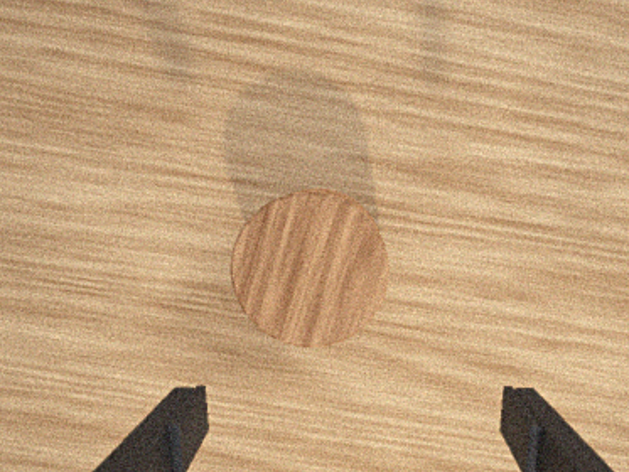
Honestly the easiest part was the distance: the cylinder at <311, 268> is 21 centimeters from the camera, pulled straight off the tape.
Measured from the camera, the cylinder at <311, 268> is 21 centimeters away.
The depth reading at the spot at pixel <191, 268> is 27 centimeters.
